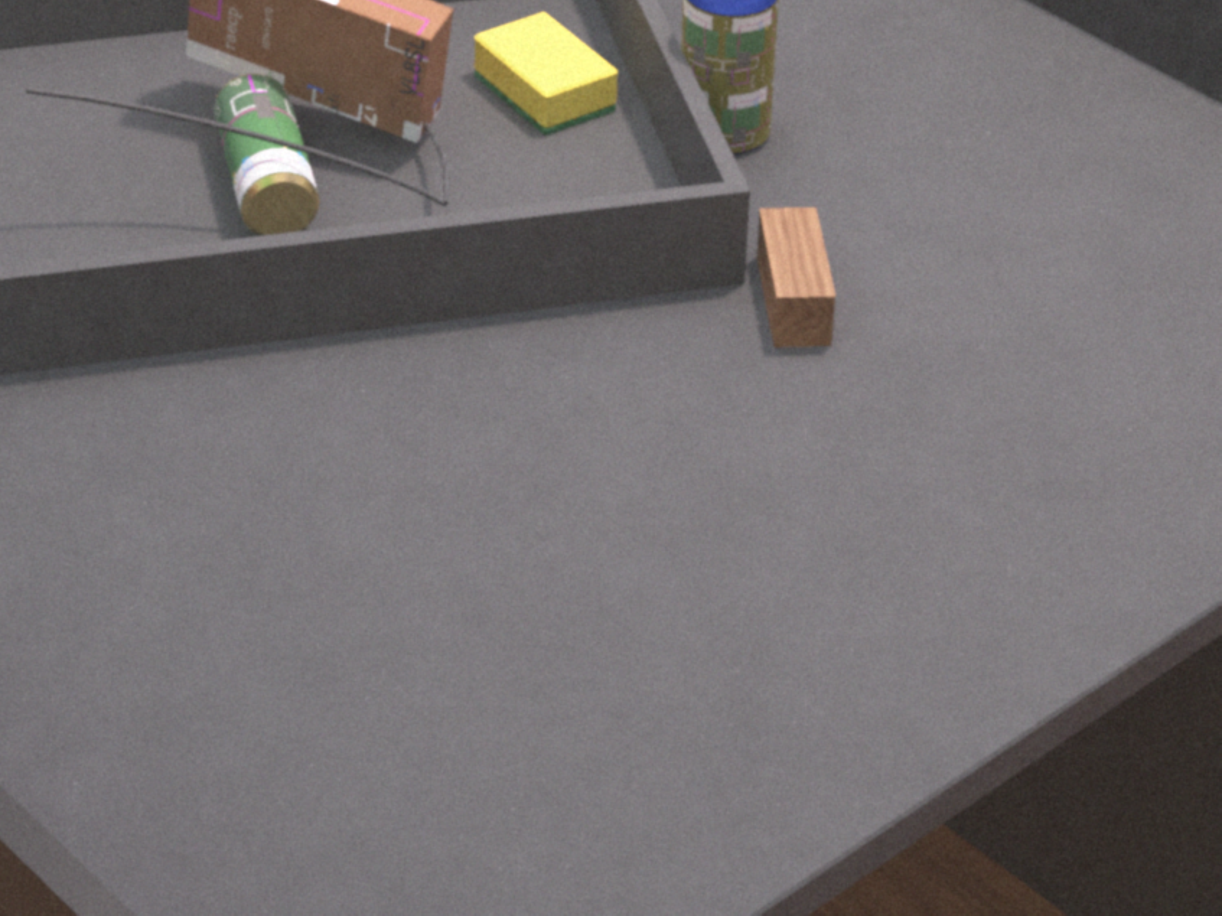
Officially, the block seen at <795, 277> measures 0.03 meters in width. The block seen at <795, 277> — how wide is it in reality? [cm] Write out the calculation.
True span ≈ 3.0 cm (from the question)
There's nothing to calculate: the width is 3.0 cm.
